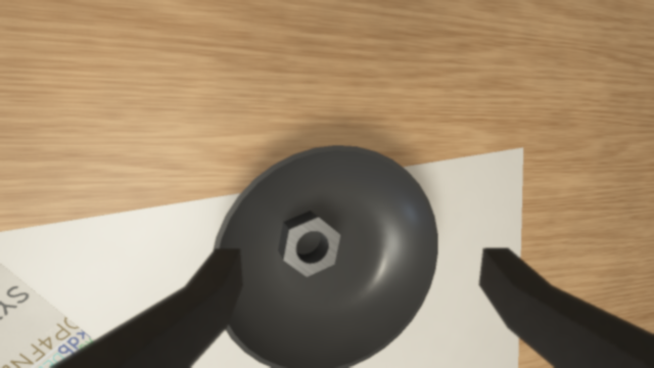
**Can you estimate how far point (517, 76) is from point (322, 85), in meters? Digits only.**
0.147

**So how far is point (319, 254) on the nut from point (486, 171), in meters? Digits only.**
0.14

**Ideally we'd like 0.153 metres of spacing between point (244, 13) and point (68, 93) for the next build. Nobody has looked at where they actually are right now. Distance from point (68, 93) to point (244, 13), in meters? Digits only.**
0.099

